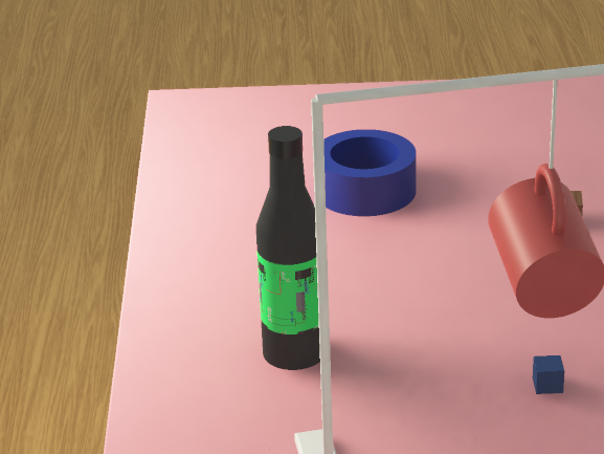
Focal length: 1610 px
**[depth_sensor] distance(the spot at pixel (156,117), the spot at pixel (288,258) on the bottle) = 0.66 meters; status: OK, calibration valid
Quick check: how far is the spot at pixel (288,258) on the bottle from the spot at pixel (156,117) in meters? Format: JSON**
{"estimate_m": 0.66}

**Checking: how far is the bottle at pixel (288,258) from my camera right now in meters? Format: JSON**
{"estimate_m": 1.67}

